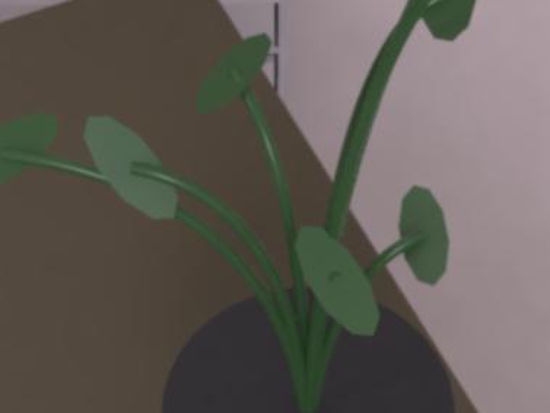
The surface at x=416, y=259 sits 53 centimeters from the camera.
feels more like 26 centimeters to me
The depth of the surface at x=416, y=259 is 53 centimeters.
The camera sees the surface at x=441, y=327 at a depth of 183 centimeters.
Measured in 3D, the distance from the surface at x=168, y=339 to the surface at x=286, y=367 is 12 centimeters.
